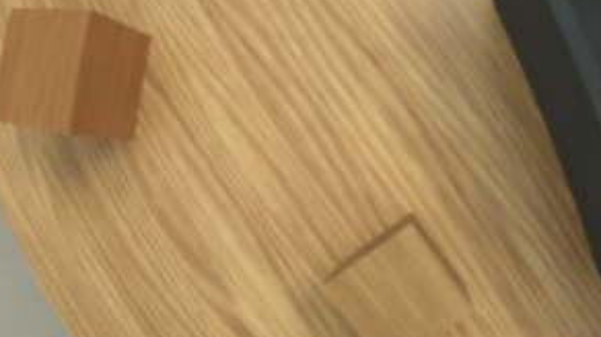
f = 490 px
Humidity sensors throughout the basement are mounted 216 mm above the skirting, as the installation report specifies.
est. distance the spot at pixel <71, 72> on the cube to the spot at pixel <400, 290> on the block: 150 mm.
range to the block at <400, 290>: 164 mm.
